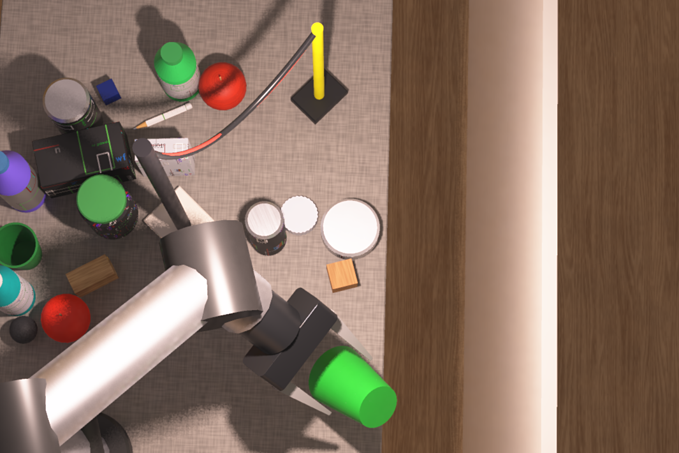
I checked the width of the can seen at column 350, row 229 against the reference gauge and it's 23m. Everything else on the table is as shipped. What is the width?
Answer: I think there's been a mix-up: it looks like 0.08m, not 23m.
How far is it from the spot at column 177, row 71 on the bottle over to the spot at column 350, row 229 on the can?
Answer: 0.33m.
